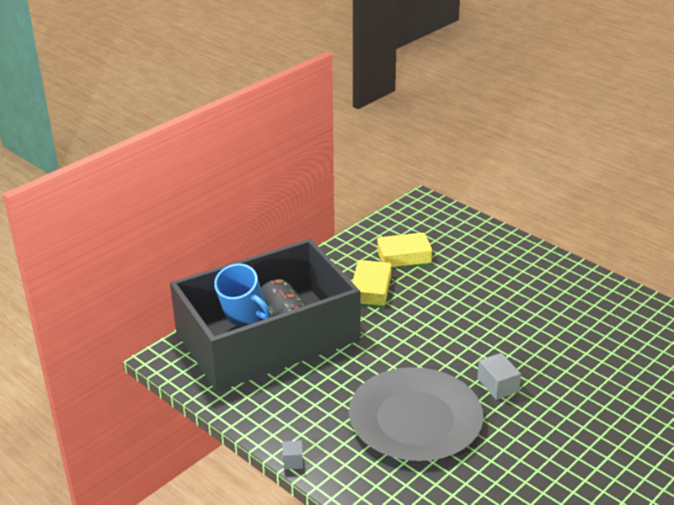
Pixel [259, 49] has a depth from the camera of 497 cm.
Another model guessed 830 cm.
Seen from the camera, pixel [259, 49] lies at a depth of 497 cm.
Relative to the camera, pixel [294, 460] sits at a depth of 172 cm.
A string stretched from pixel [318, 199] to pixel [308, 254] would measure 63 cm.
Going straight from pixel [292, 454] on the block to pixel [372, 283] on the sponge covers 49 cm.
